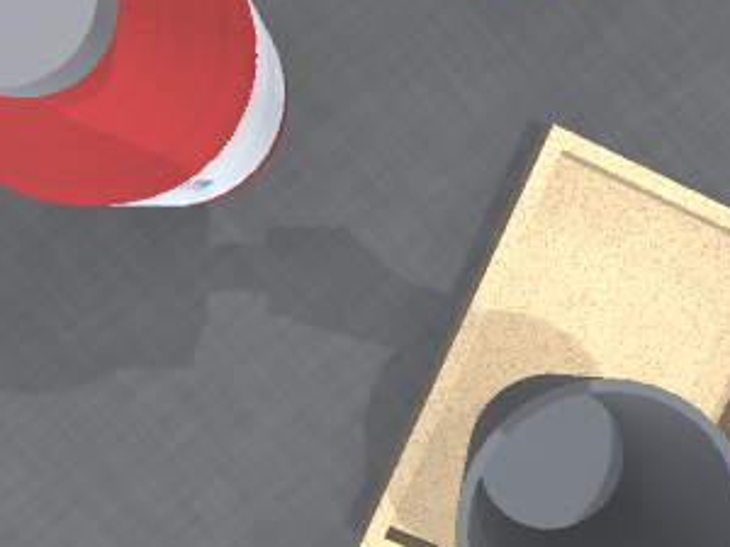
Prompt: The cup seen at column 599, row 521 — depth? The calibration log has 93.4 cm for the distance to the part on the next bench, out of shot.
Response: About 31.3 cm.

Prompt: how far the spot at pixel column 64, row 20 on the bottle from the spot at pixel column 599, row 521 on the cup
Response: I'd say 22.1 cm.

